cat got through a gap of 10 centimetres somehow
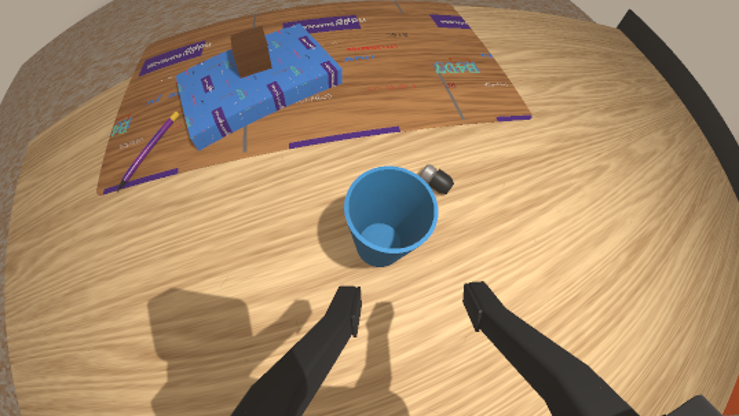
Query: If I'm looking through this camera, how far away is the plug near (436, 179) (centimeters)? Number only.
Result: 29.8
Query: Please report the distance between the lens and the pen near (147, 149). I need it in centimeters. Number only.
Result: 30.4
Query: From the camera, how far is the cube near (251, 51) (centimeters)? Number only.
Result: 30.5
